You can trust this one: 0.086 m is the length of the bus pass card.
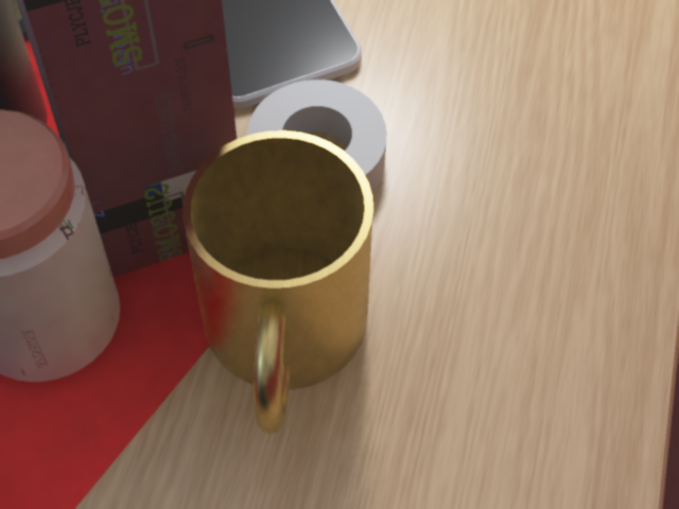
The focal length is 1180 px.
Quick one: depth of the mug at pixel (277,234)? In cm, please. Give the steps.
Real span ≈ 10.6 cm
Opposite edges: (263, 133), (311, 385)
Span in pixels = √((311 − 263)² + (385 − 133)²) = 257 px
Depth = focal length × real span / span in pixels = 1180 × 10.6 / 257 = 48.7 cm
